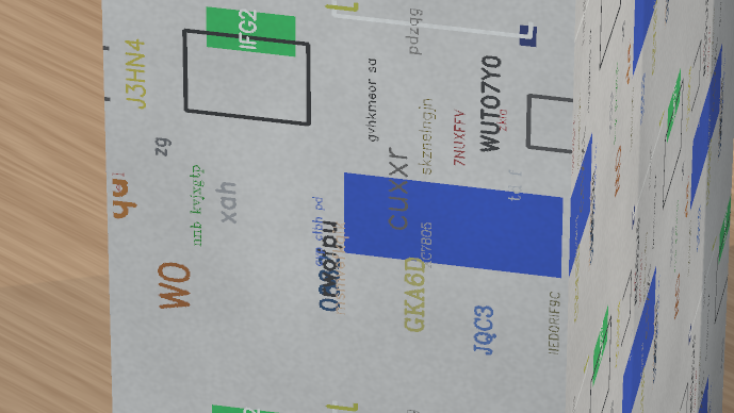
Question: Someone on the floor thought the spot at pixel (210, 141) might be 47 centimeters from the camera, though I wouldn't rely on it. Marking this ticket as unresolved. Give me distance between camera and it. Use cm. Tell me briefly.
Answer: It's about 75.6 cm away.

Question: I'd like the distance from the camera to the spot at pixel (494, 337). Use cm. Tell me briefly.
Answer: Depth: 76.4 cm.

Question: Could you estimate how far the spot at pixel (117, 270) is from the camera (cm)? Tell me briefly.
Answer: 77 cm from the camera.

